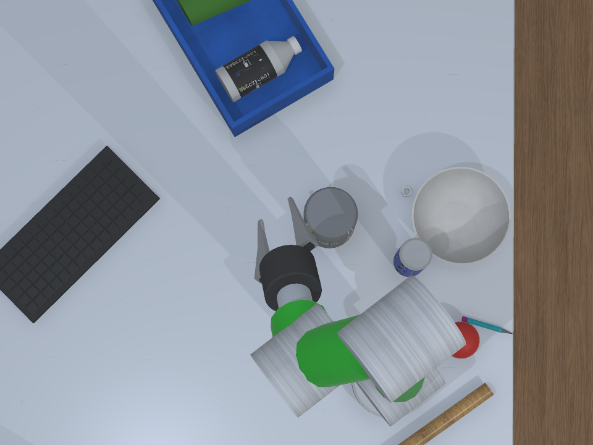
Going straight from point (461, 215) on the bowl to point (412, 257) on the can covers 0.6 ft.
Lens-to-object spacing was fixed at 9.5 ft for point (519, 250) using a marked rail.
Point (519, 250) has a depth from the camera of 9.5 ft.
